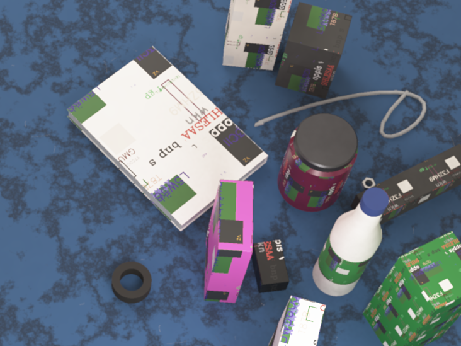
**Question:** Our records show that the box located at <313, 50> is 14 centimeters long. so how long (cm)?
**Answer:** 14 centimeters

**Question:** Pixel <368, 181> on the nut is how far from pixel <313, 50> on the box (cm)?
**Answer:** about 22 centimeters

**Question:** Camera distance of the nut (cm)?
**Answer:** about 170 centimeters

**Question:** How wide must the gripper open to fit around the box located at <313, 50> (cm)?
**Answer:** about 8 centimeters

